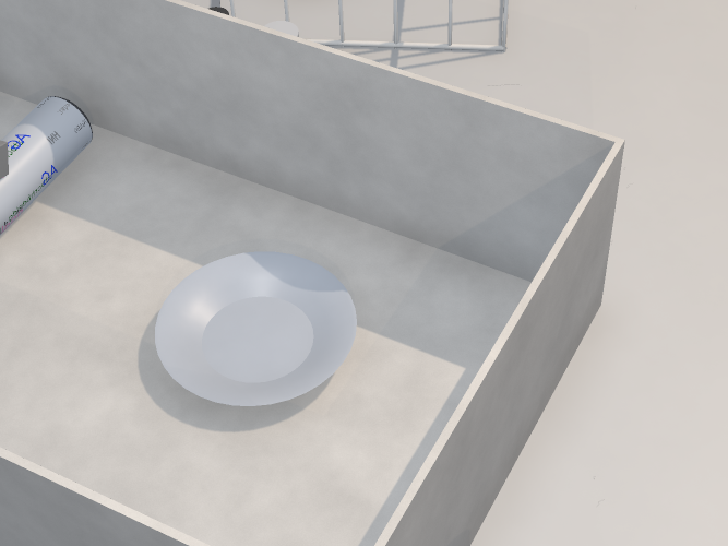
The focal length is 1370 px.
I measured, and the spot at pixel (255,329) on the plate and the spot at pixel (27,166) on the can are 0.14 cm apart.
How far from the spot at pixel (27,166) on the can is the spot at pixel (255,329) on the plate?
I think there's been a mix-up: it looks like 24 cm, not 0.14 cm.
